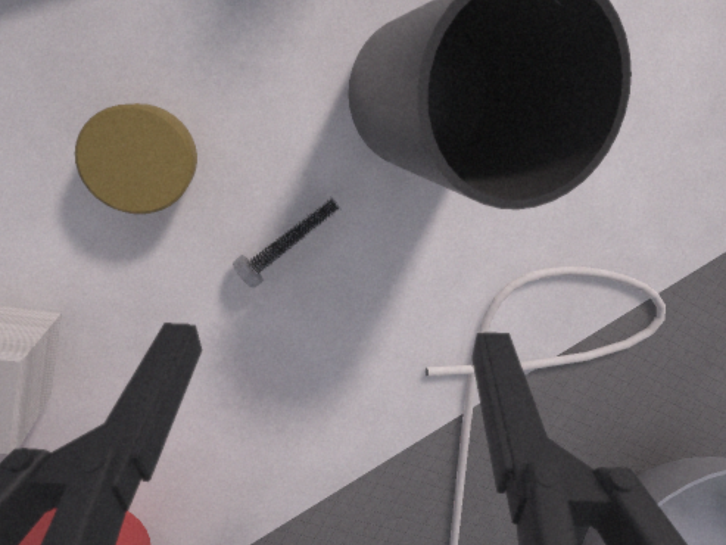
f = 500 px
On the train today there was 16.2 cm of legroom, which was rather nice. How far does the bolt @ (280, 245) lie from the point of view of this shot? 21.9 cm
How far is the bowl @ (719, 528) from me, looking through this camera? 35.9 cm
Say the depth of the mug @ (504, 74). 20.5 cm
